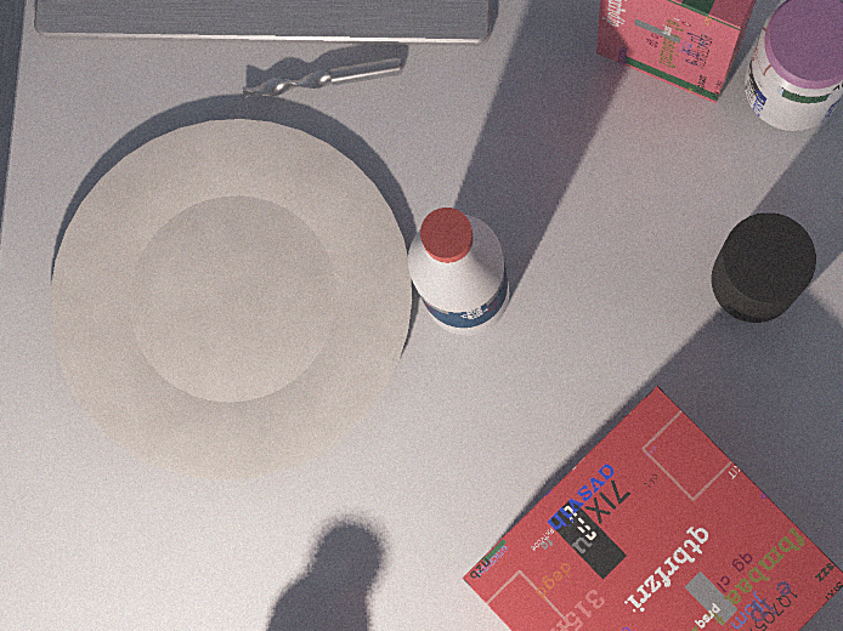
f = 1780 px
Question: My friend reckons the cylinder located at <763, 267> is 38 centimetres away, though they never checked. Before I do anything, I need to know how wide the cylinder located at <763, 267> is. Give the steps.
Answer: Distance ≈ 115.5 cm
Edge pixels: (722, 247), (804, 289)
Size in the image = √((804 − 722)² + (289 − 247)²) = 92 px
True size = distance × size in the image / focal length = 115.5 × 92 / 1780 = 6.0 cm
